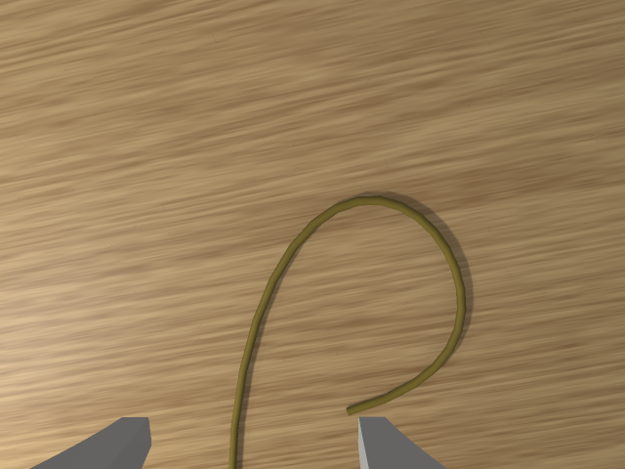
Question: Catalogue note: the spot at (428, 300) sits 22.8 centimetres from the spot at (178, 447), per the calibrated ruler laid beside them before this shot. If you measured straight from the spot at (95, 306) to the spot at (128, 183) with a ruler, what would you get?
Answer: It comes to 9.6 centimetres.

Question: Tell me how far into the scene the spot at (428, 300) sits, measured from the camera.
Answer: 30.9 centimetres from the camera.

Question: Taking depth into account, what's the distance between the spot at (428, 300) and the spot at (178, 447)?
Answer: Using the given value, 22.8 centimetres.

